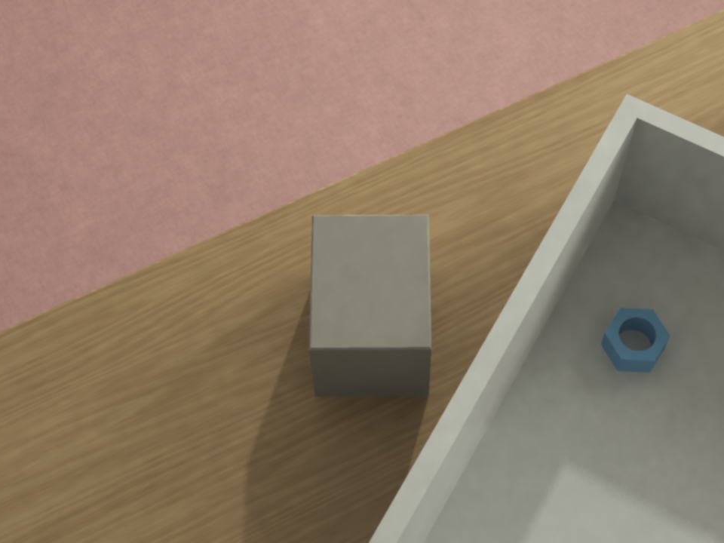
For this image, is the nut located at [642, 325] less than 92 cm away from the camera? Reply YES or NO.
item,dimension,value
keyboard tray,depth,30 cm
YES
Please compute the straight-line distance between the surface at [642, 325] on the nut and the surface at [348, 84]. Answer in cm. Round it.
approx. 125 cm
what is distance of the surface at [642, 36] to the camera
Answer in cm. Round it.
approx. 188 cm
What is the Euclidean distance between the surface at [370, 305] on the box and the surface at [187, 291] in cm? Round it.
approx. 11 cm
